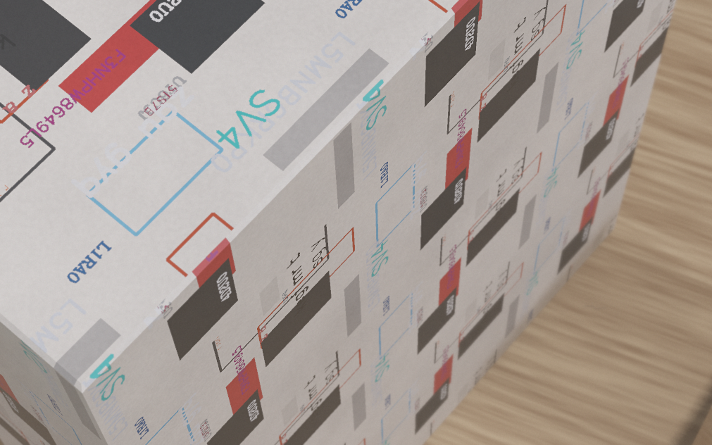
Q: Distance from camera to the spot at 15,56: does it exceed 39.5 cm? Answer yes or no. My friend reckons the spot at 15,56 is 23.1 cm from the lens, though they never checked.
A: No
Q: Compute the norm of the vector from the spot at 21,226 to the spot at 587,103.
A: 15.6 cm
